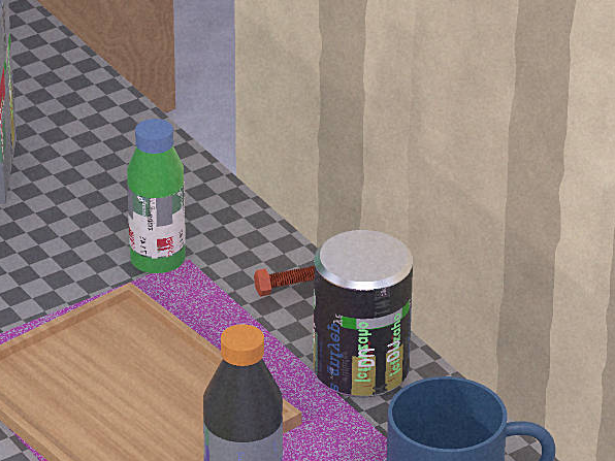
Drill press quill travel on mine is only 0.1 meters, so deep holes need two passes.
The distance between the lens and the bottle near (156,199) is 2.4 meters.
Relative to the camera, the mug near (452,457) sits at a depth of 2.14 meters.
